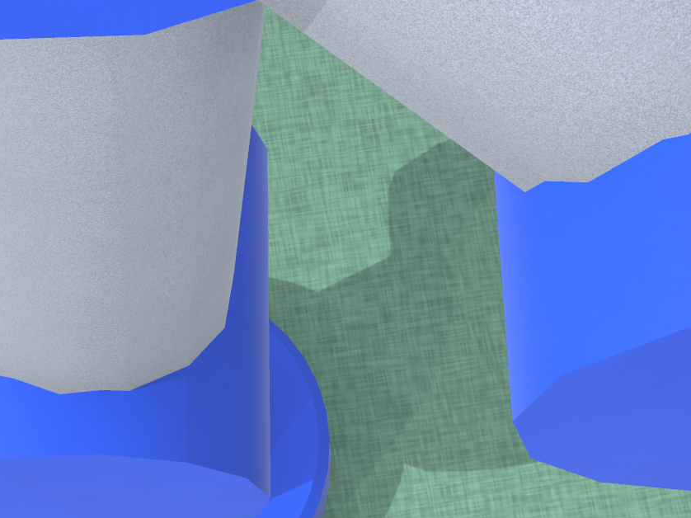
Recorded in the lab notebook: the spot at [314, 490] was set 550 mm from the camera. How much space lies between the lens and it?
550 mm
